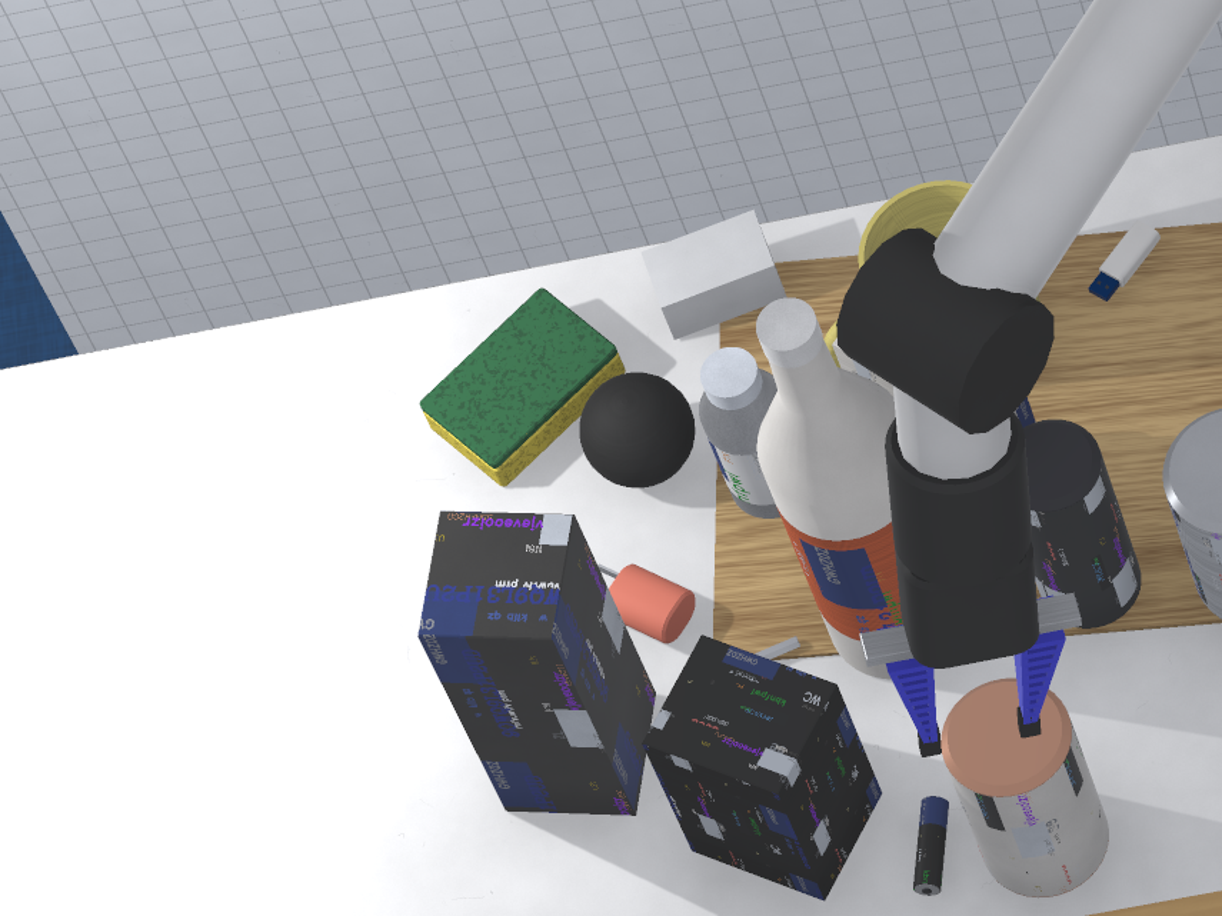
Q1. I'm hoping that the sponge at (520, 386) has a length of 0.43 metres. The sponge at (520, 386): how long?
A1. I'd say 0.1 metres.

